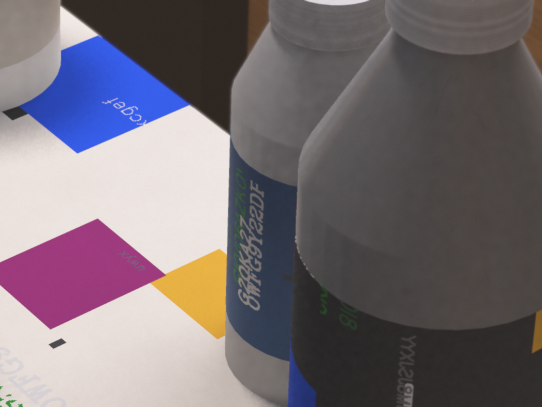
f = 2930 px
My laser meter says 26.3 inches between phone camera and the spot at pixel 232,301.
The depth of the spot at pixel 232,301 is 26.3 inches.
